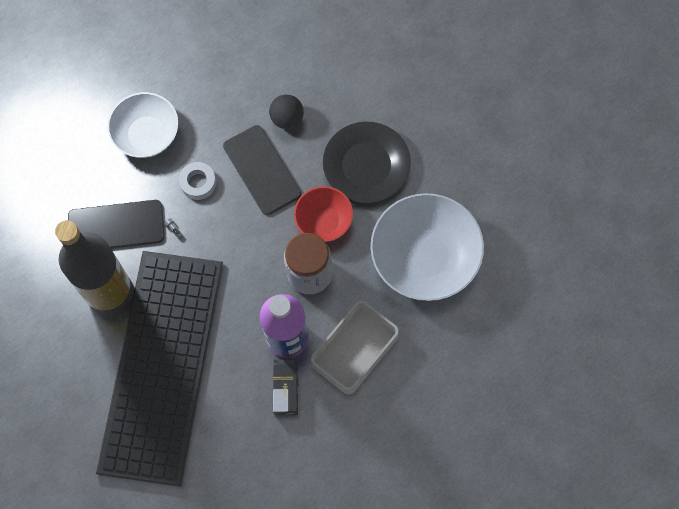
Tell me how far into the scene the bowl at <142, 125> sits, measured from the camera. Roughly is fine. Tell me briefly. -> The scene depth at the bowl at <142, 125> is 2 m.
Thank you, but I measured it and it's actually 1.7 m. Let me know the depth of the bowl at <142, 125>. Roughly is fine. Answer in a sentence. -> The z-distance from the camera to the bowl at <142, 125> is 1.7 m.
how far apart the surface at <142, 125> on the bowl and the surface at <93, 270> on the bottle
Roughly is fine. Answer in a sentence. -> The distance from the surface at <142, 125> on the bowl to the surface at <93, 270> on the bottle is 0.3 m.
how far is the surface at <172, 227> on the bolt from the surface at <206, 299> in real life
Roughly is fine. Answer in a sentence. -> A string stretched from the surface at <172, 227> on the bolt to the surface at <206, 299> would measure 0.1 m.
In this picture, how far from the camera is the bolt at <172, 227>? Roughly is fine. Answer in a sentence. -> Seen from the camera, the bolt at <172, 227> lies at a depth of 1.6 m.
